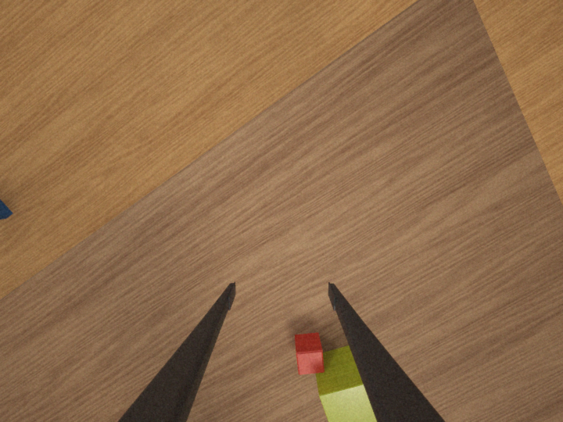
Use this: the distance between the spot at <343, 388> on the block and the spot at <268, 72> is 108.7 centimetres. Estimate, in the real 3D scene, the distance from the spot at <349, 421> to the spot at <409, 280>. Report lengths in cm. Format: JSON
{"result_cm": 16}
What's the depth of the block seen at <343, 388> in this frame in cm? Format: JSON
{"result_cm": 21.9}
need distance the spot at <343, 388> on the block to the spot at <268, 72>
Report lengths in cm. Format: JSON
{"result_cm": 108.7}
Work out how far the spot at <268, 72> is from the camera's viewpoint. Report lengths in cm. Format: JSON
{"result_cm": 96}
